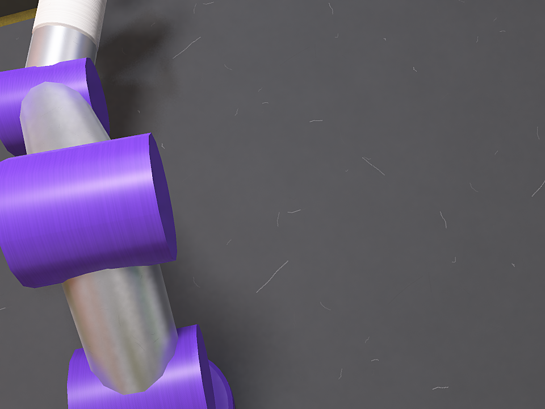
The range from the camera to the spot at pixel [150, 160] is 12.5in.
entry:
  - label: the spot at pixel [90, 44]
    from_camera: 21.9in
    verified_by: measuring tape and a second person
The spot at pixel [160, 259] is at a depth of 13.3in.
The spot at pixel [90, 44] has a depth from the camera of 21.9in.
